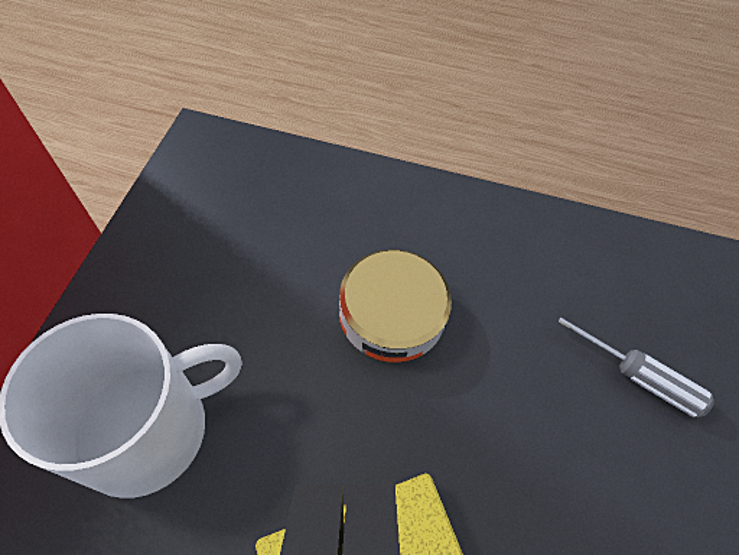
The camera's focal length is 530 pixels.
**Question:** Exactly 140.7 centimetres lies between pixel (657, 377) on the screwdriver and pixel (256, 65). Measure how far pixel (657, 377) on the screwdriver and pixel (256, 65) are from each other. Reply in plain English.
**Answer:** Based on your figure, 140.7 centimetres.

